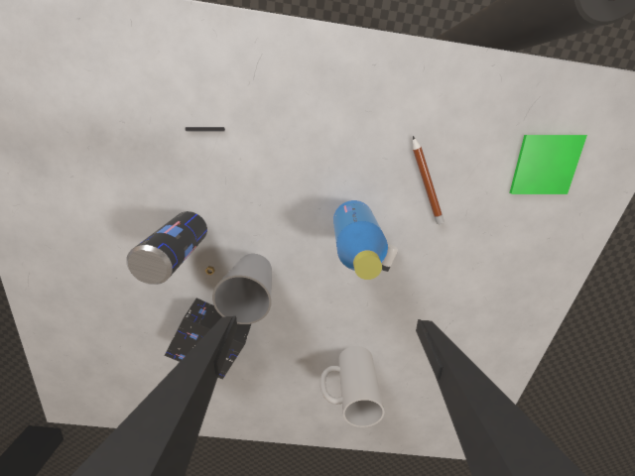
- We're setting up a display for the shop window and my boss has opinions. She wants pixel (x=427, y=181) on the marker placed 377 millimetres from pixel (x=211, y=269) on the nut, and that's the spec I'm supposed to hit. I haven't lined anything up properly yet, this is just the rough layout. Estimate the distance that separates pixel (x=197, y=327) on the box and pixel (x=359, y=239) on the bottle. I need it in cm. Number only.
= 31.2
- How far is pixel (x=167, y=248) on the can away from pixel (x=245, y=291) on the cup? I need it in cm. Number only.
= 16.4
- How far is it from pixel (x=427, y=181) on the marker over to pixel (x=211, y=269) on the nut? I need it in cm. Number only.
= 36.5
